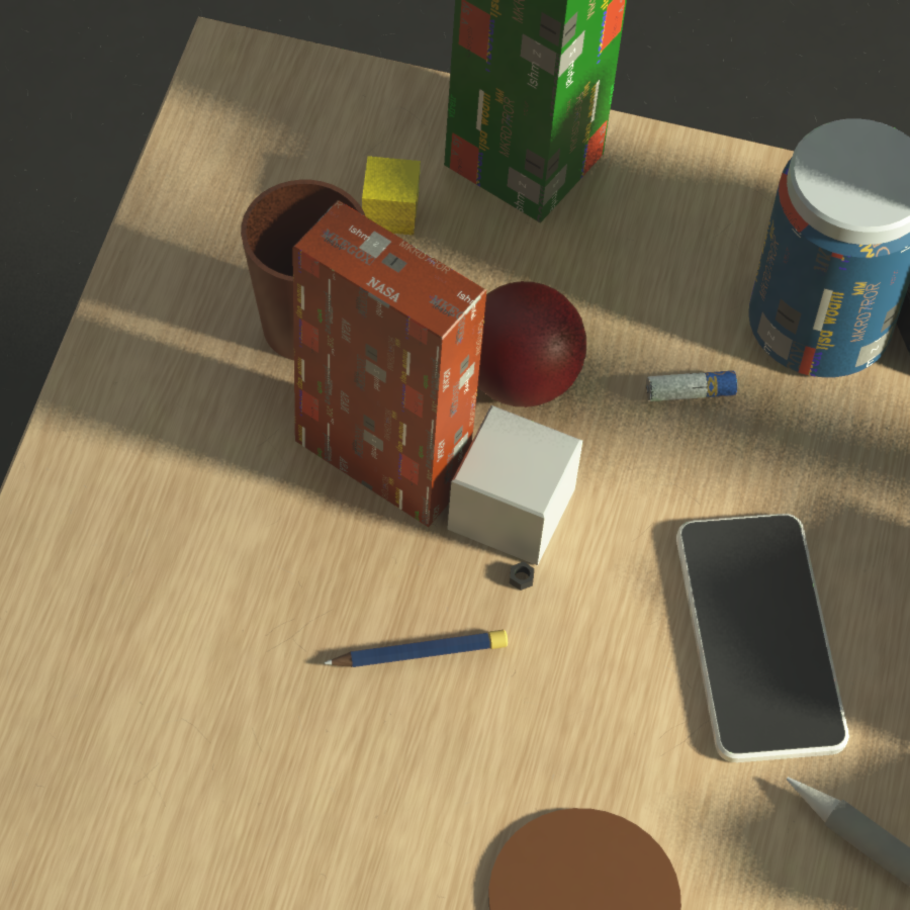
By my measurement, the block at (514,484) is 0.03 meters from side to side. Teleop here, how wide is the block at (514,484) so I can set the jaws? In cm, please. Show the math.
Actual size = 3.0 cm (as stated)
Answer: 3.0 cm
